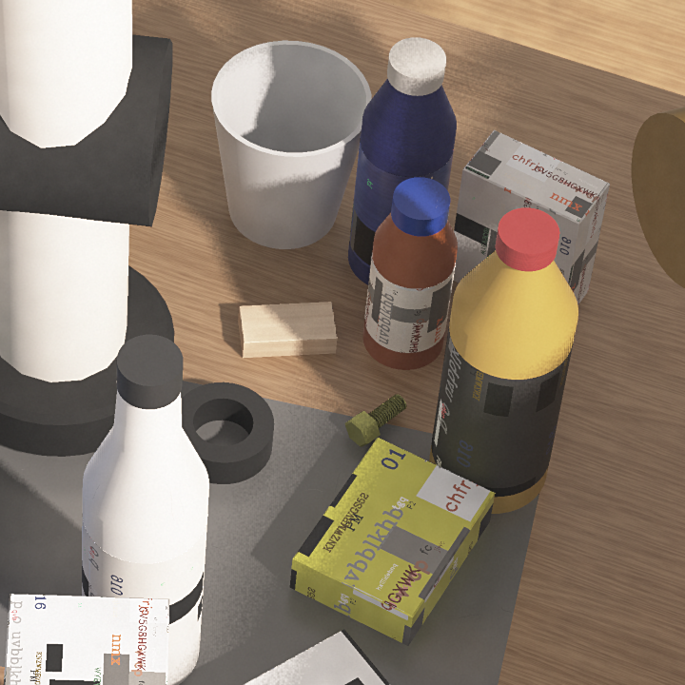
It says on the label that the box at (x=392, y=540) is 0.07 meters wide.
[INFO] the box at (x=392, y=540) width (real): 0.07 meters
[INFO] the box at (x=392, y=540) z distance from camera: 1.53 meters
